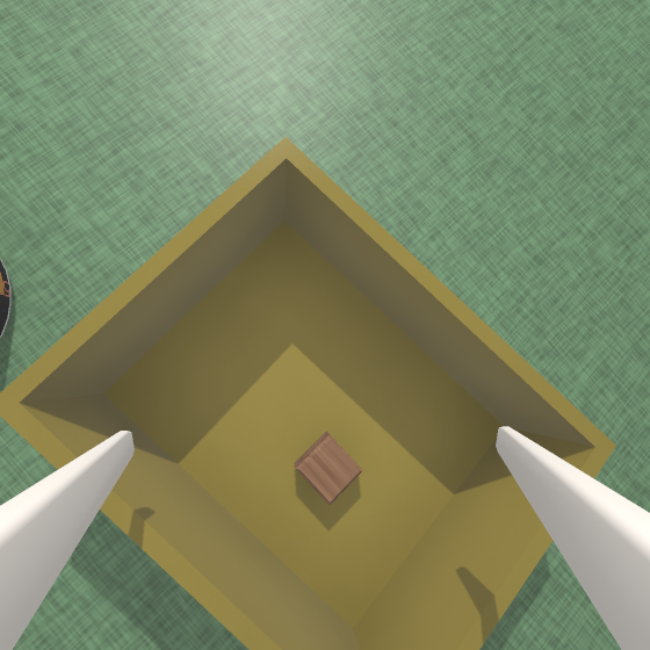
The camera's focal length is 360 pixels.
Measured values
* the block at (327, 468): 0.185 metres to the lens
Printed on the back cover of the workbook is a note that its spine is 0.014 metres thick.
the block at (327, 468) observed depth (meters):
0.185
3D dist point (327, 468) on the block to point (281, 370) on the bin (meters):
0.057
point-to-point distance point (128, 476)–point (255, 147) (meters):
0.191
